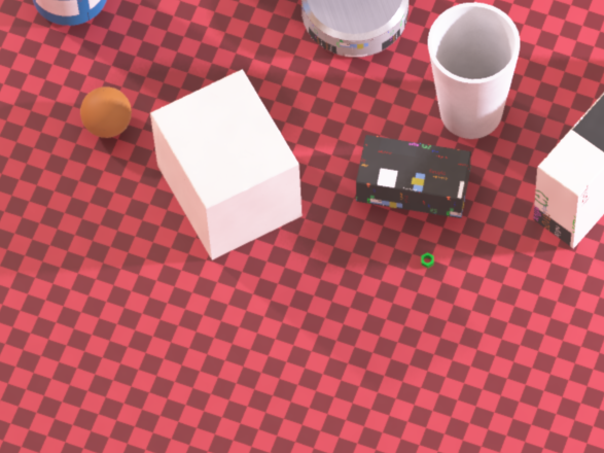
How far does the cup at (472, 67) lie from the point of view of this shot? 2.68 m
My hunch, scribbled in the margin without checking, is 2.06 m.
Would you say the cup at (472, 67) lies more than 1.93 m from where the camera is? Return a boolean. true
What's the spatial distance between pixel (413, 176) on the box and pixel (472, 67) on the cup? 0.11 m
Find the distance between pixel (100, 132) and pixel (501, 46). 0.32 m
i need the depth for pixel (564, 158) 2.58 m
